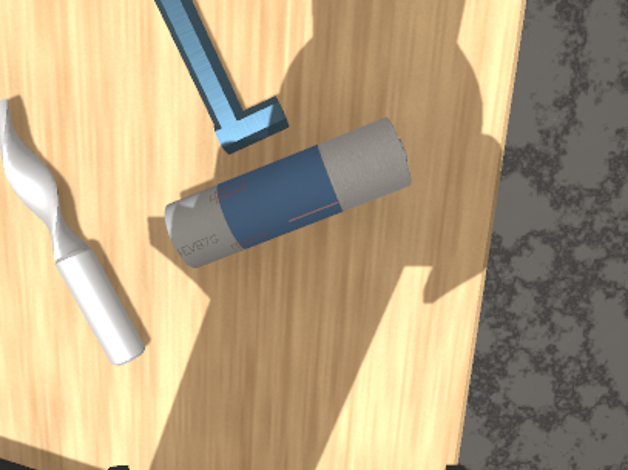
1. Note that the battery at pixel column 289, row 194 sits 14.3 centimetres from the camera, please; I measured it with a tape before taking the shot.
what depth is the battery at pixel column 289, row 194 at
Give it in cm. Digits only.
14.3
